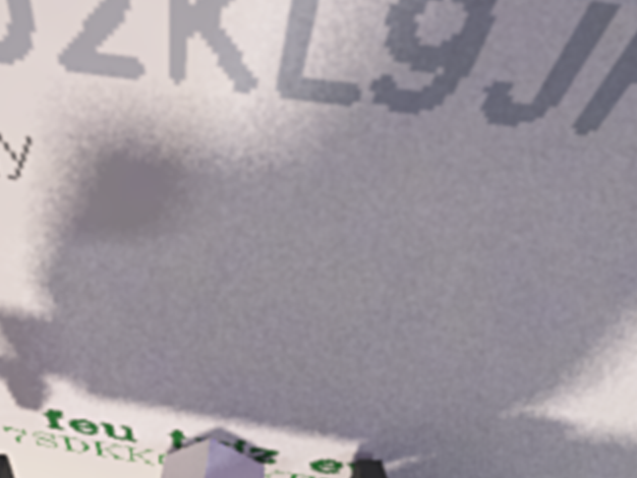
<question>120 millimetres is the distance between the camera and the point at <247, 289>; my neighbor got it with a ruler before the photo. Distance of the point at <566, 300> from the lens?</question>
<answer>123 millimetres from the camera.</answer>
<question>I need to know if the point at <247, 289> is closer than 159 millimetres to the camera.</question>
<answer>yes</answer>
